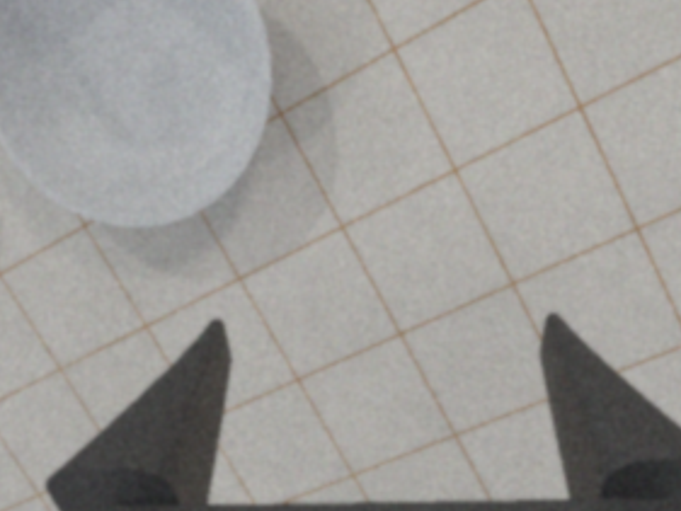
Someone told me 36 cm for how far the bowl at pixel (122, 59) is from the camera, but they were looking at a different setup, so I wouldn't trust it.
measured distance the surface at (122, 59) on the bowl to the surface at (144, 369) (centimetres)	14.6
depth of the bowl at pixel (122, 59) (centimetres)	29
